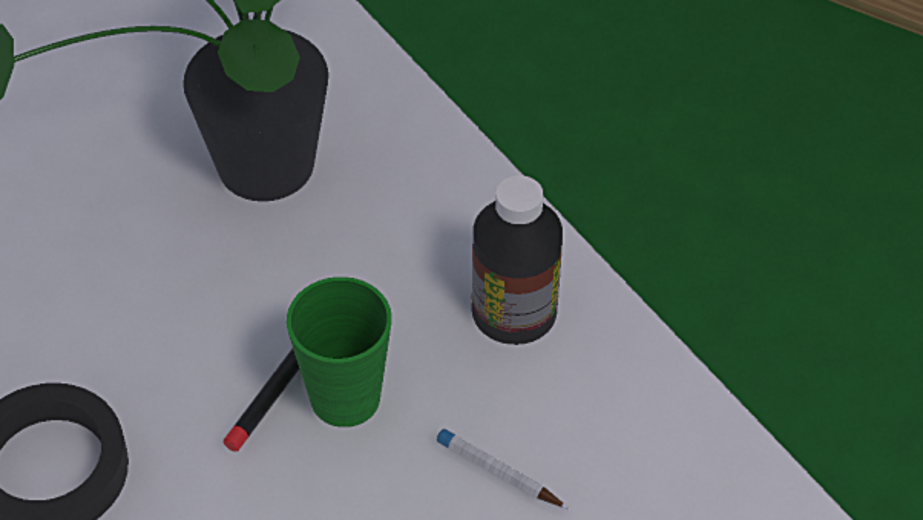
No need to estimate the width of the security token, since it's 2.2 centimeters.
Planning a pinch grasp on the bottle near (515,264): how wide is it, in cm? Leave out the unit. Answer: 5.7
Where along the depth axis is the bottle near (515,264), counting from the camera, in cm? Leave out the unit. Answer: 120.3
